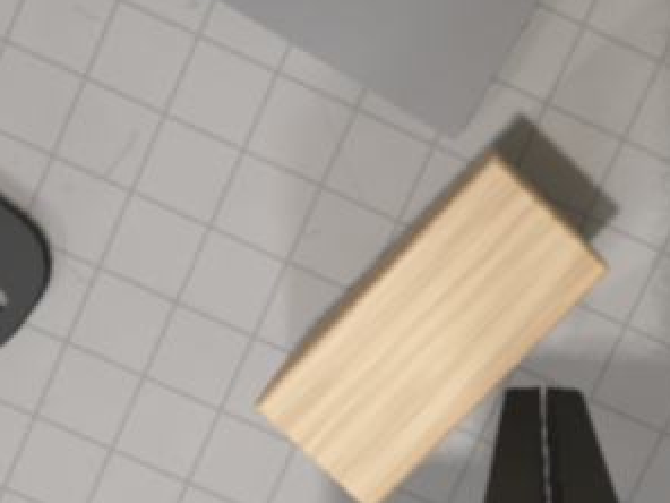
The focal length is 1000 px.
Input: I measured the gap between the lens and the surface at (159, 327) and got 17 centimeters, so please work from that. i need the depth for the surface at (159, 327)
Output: 17 centimeters
